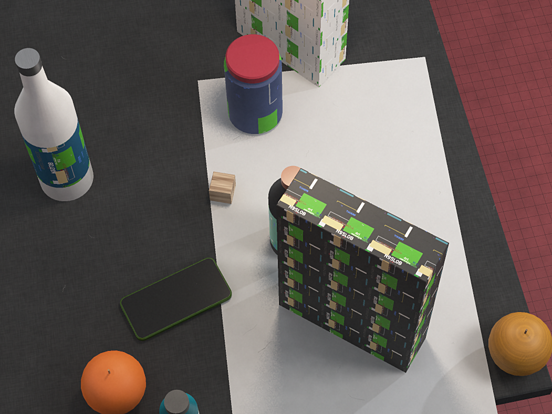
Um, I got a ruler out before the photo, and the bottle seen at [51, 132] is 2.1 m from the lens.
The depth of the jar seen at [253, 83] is 2.22 m.
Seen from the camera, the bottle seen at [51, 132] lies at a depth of 2.1 m.
